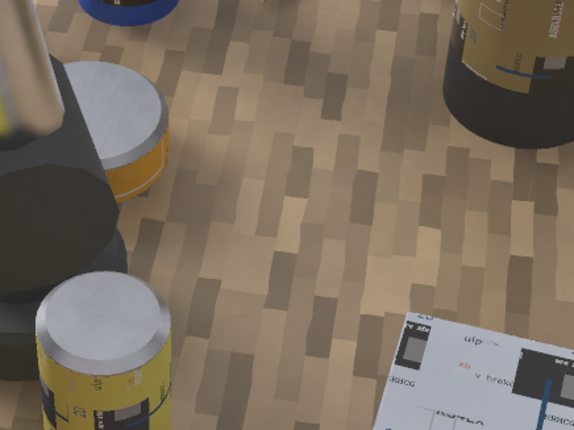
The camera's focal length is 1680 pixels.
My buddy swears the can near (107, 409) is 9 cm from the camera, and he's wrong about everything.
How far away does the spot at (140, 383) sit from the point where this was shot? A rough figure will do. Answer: 65 cm
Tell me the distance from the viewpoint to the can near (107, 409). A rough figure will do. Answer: 65 cm
